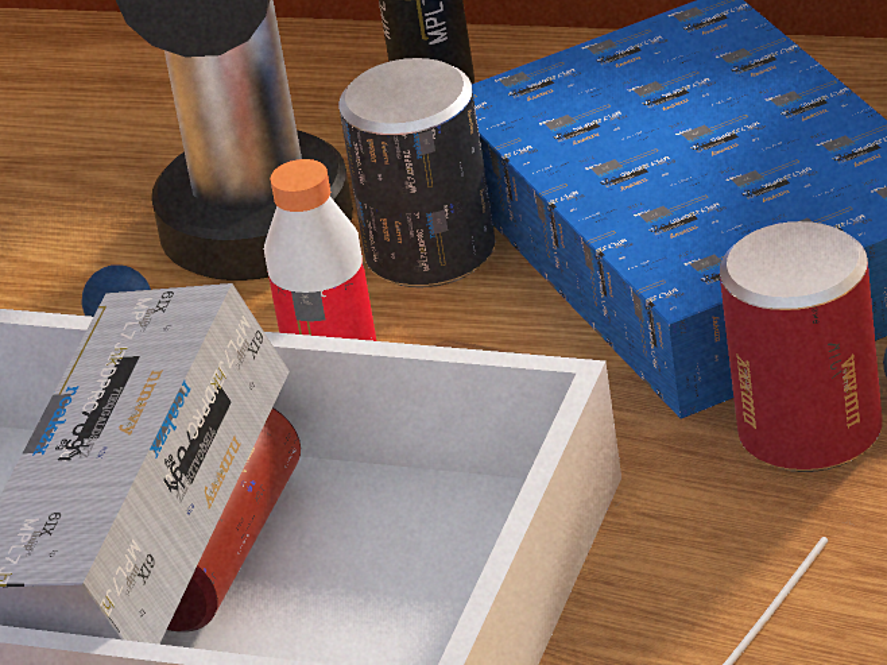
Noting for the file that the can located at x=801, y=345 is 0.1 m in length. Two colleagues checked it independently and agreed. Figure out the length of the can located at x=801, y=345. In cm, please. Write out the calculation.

True span = 10.0 cm (from the question)
There's nothing to calculate: the length is 10.0 cm.
